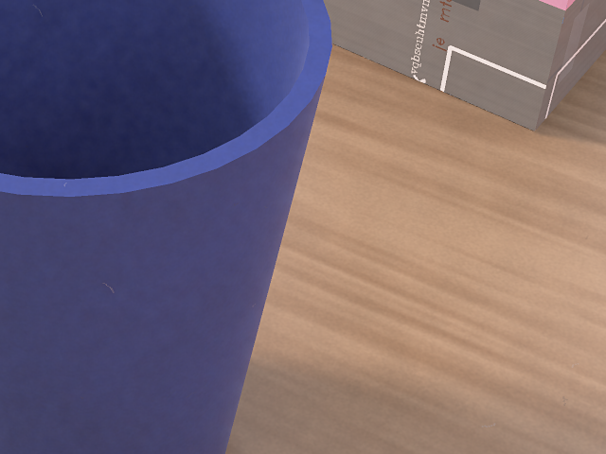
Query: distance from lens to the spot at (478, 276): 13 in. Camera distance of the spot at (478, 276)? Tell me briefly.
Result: From what you told me, 13 in.
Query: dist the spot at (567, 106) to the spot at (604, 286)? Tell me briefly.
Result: Straight line: 2.7 in.
